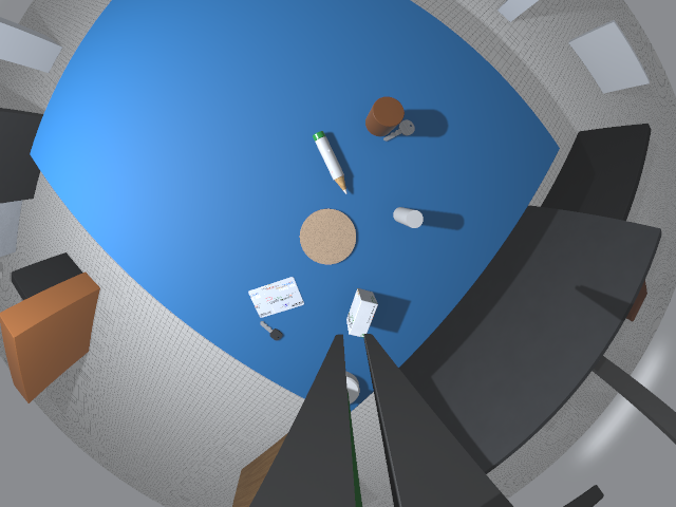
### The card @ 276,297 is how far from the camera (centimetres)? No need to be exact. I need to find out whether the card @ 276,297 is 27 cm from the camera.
44 cm

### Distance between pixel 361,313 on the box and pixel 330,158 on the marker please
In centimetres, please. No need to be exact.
24 cm

